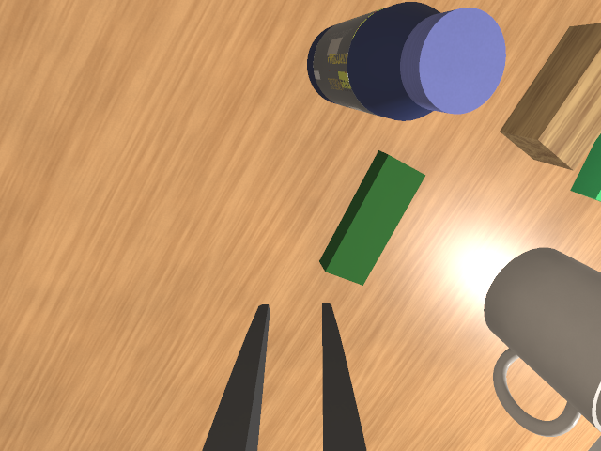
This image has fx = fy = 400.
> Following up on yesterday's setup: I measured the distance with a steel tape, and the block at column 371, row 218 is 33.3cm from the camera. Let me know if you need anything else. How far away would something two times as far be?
That comes to 66.6cm.
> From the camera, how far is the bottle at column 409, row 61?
The z-distance from the camera to the bottle at column 409, row 61 is 16.1cm.
